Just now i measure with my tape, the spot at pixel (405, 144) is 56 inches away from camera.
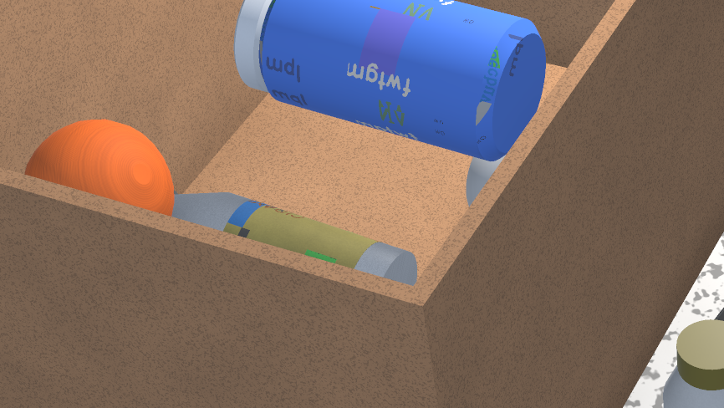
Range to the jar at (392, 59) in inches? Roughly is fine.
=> 48 inches.
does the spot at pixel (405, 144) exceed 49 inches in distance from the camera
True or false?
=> True.
